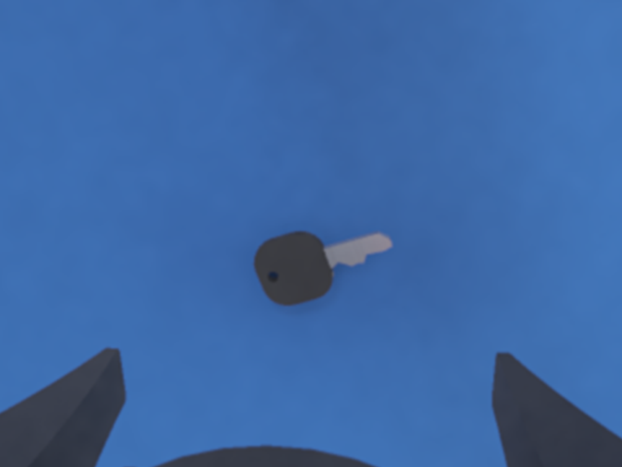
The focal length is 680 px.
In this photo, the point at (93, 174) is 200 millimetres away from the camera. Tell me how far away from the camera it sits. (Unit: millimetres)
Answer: 200 millimetres.
